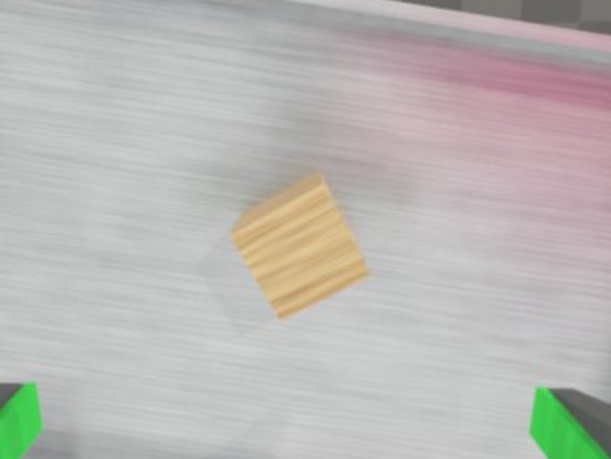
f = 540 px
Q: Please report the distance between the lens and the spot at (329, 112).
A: 217 mm.
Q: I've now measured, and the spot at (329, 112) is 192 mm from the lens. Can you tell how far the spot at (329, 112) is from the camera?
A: 192 mm.
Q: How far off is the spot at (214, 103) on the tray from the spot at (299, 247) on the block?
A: 62 mm.
